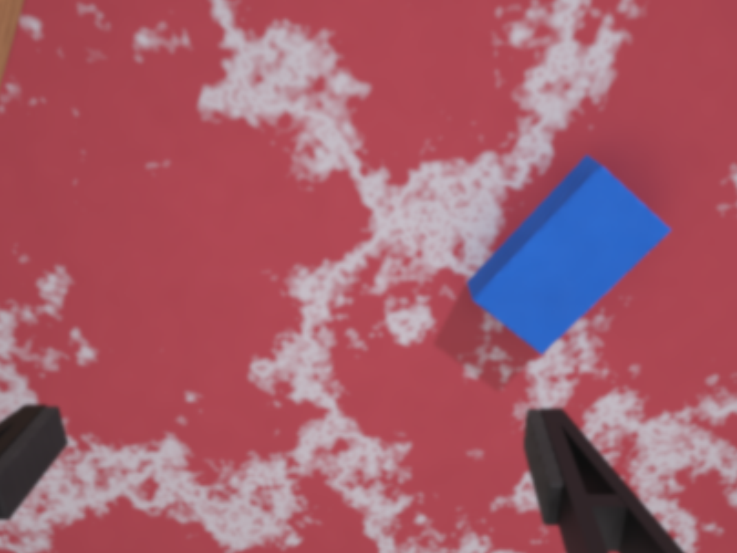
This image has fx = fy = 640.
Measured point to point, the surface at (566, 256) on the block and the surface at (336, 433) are 147 mm apart.
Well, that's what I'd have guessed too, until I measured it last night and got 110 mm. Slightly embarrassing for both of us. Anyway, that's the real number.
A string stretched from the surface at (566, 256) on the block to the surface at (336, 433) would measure 110 mm.
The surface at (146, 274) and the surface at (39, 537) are 132 mm apart.
